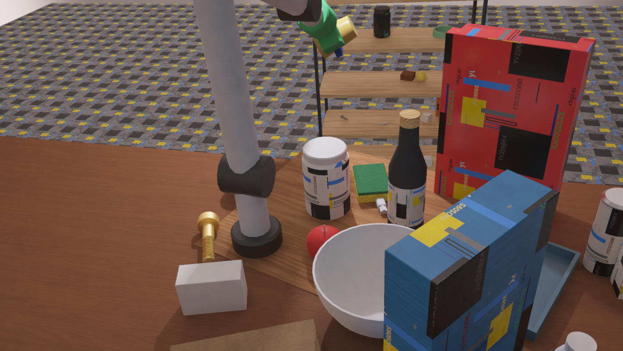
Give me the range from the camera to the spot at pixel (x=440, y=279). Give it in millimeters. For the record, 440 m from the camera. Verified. 440 m can't be right. It looks like about 435 millimeters.
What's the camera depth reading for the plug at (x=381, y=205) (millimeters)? Roughly 957 millimeters.
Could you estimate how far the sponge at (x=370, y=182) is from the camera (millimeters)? Roughly 999 millimeters.
